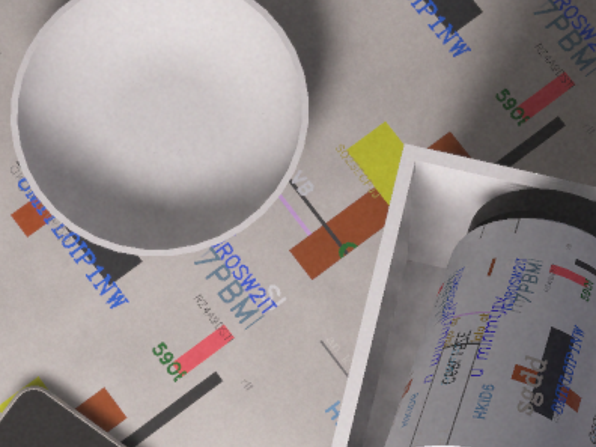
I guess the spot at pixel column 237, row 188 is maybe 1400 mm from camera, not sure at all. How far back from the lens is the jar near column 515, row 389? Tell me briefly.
Estimated at 595 mm.
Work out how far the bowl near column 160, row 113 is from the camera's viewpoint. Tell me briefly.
I'd estimate 848 mm.
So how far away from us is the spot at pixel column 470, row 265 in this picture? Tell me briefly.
Depth: 643 mm.
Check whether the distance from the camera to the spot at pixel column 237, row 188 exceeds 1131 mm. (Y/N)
N
